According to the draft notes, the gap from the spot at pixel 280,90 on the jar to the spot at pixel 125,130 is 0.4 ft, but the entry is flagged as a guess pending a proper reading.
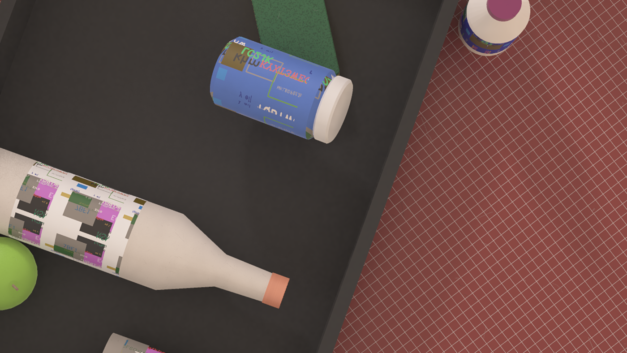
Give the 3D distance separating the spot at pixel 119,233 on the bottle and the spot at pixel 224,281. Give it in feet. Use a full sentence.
The straight-line distance between the spot at pixel 119,233 on the bottle and the spot at pixel 224,281 is 0.4 ft.
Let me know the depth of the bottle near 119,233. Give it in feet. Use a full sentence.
The camera is separated from the bottle near 119,233 by 4.4 ft.
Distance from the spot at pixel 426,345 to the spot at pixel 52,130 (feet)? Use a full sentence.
The segment joining the spot at pixel 52,130 and the spot at pixel 426,345 has a length of 1.4 ft.
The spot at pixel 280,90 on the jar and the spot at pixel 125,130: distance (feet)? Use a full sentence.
A string stretched from the spot at pixel 280,90 on the jar to the spot at pixel 125,130 would measure 0.6 ft.
